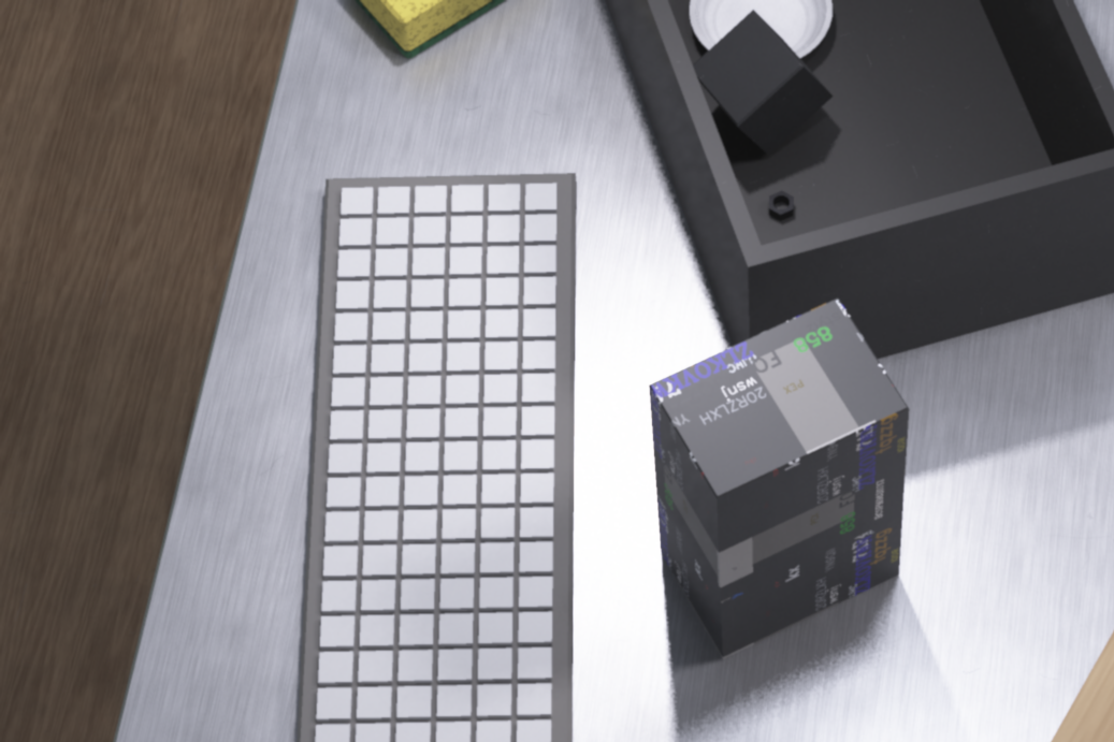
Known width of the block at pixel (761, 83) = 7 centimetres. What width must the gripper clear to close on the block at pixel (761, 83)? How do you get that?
Actual size = 7.0 cm (your figure)
No estimate is needed, so the answer is 7.0 cm.
